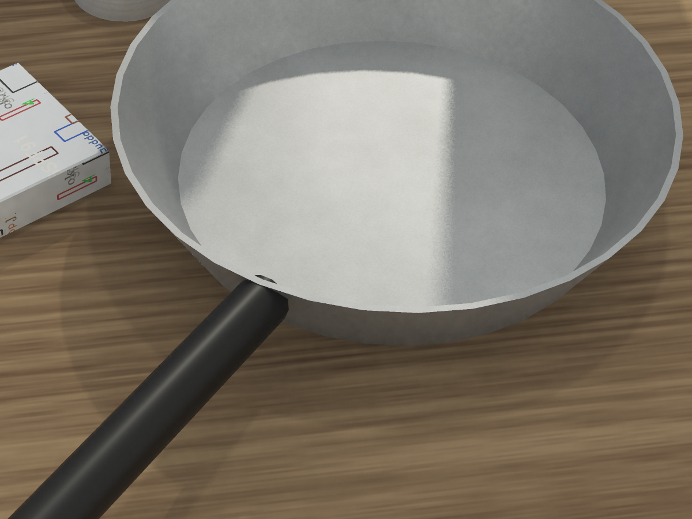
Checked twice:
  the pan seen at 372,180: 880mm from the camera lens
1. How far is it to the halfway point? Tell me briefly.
That comes to 440mm.
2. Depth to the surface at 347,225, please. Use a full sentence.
The camera sees the surface at 347,225 at a depth of 859mm.
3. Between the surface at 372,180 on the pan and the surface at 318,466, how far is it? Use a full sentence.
A string stretched from the surface at 372,180 on the pan to the surface at 318,466 would measure 160mm.
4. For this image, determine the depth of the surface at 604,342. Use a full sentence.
The camera sees the surface at 604,342 at a depth of 822mm.
